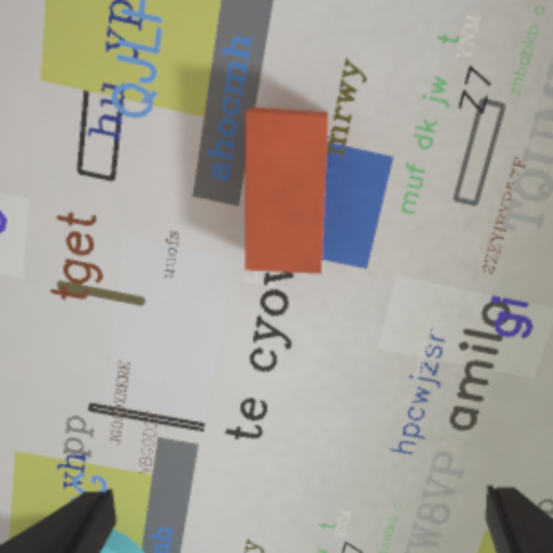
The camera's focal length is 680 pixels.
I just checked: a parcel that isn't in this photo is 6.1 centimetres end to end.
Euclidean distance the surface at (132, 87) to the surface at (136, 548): 27.8 centimetres.
